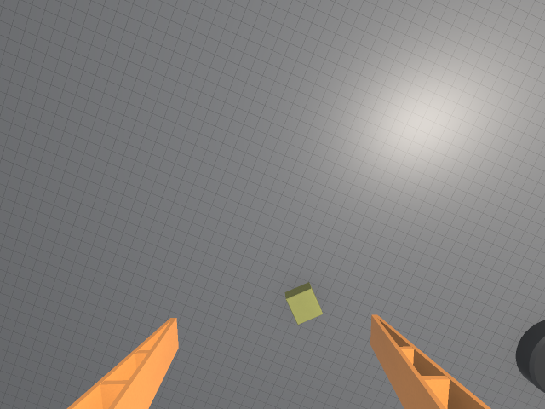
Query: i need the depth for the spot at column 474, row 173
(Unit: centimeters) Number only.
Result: 30
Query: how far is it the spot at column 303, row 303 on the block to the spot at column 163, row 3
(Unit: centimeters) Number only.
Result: 35
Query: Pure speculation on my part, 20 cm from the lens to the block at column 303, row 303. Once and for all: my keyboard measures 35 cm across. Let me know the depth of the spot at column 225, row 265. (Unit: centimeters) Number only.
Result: 31
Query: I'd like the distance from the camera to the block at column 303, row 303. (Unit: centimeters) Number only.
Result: 30
